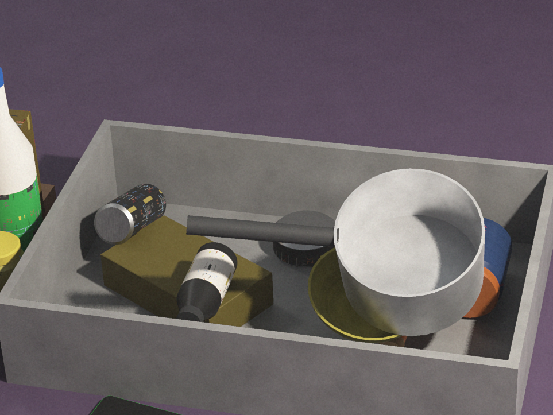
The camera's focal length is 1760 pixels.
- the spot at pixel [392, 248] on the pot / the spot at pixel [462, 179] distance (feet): 0.7
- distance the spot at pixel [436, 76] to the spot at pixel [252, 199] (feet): 1.4
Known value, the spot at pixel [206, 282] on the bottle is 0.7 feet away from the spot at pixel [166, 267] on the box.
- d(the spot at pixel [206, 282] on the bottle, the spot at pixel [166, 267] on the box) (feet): 0.7
